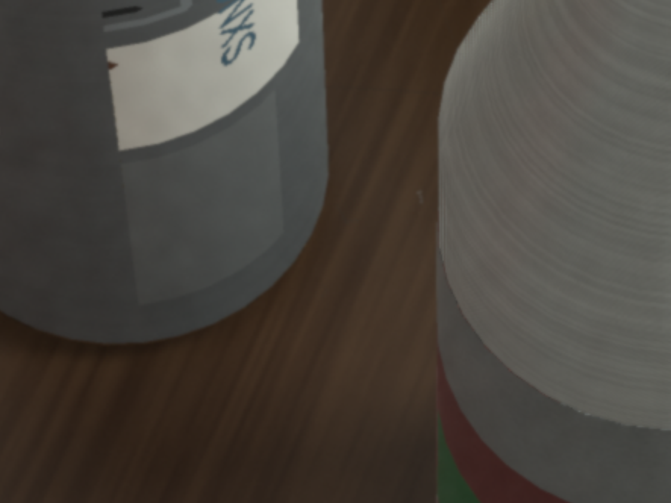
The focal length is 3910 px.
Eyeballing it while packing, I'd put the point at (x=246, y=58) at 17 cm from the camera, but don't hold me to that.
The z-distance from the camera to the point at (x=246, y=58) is 57 cm.
